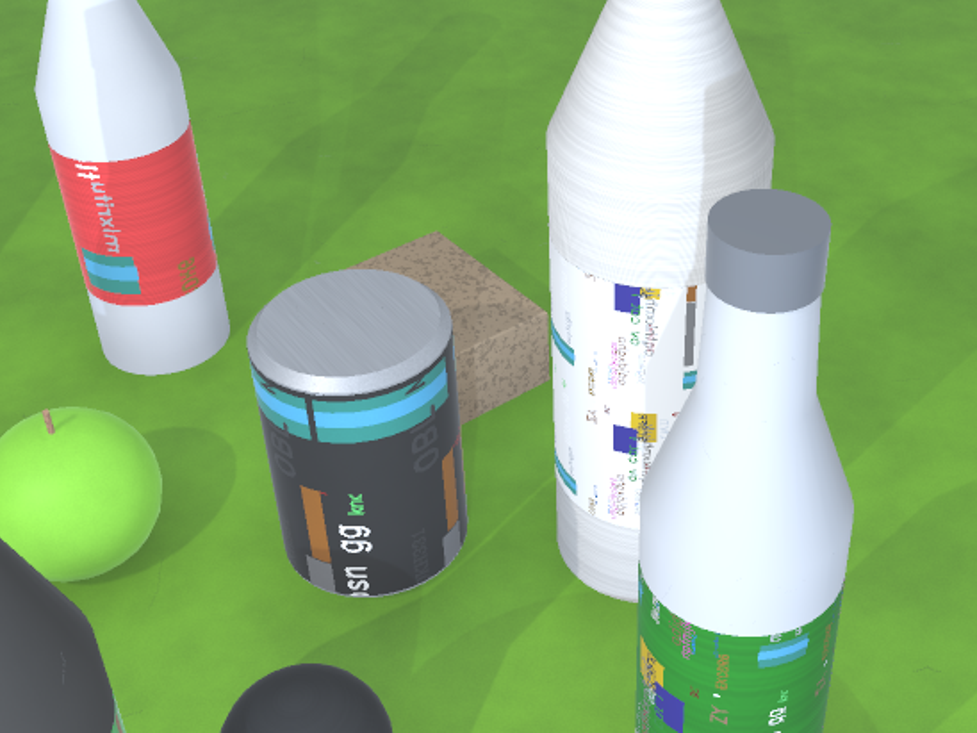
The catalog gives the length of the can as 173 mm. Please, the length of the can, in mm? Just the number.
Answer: 173
